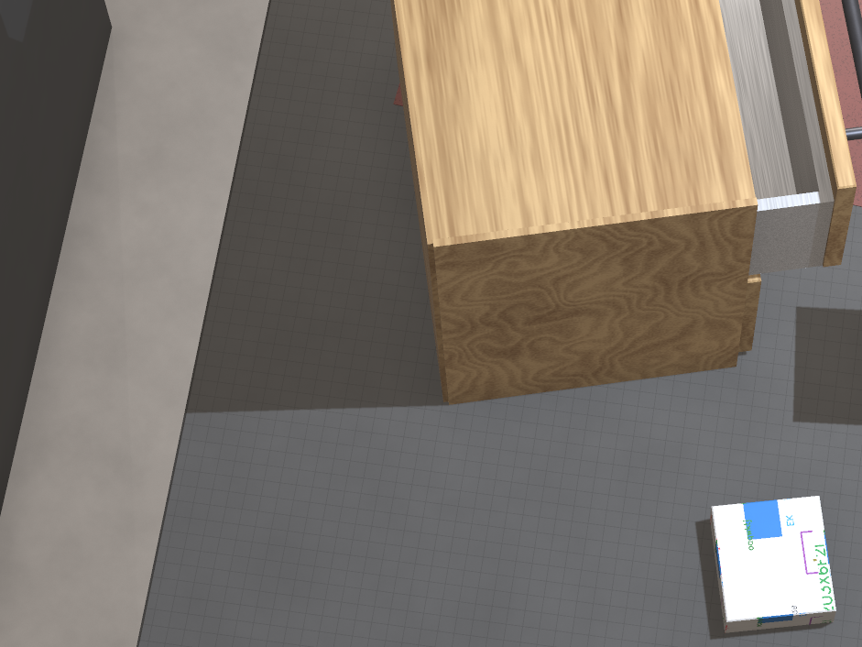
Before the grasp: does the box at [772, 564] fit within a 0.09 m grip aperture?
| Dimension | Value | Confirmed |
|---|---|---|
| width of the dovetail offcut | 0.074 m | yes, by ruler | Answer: Yes
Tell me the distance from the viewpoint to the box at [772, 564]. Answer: 2.02 m
